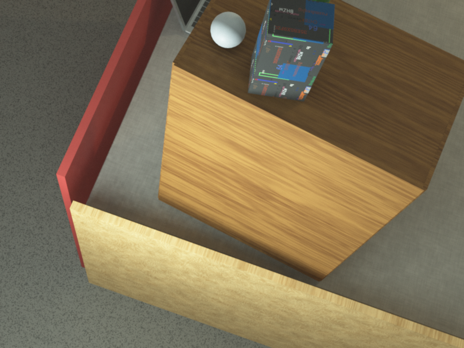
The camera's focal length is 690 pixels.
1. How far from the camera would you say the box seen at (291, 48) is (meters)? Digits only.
0.977
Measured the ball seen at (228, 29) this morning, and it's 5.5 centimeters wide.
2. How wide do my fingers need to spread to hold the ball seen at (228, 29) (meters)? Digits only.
0.055
